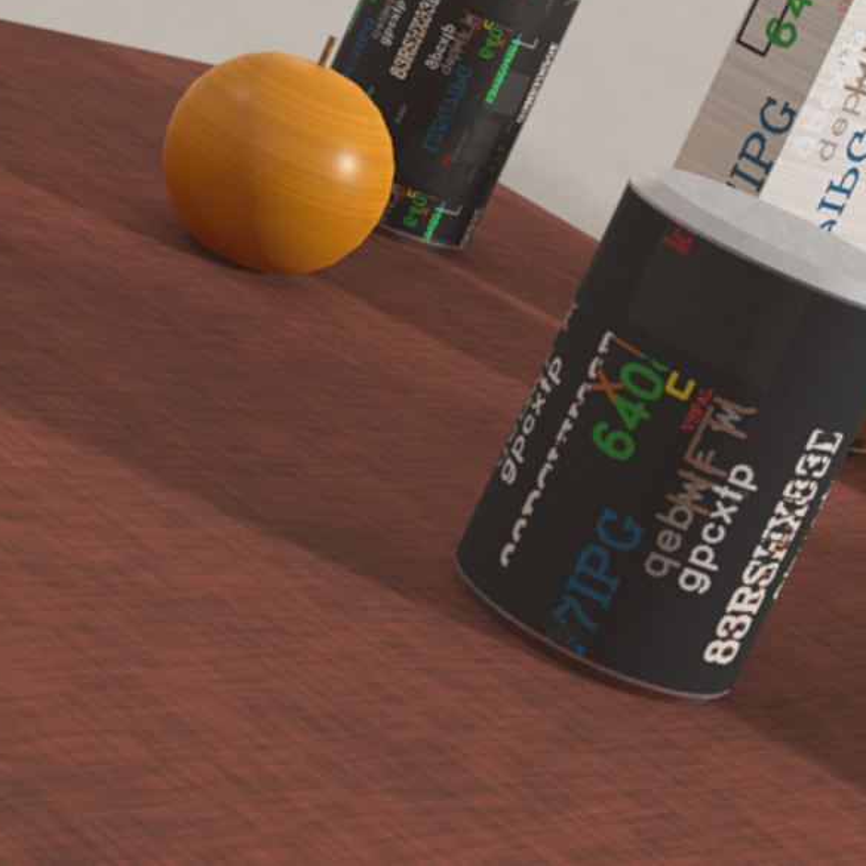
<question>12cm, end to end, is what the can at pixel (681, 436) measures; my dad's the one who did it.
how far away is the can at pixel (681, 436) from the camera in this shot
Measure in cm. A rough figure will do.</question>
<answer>66cm</answer>
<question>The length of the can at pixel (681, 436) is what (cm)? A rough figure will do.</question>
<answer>12cm</answer>
